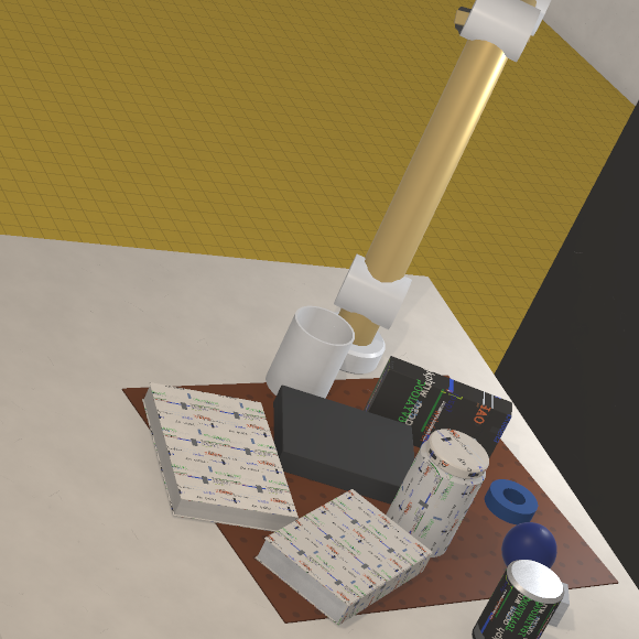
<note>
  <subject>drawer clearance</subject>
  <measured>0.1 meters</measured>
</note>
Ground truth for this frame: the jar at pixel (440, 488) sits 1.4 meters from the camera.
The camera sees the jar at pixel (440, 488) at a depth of 1.4 meters.
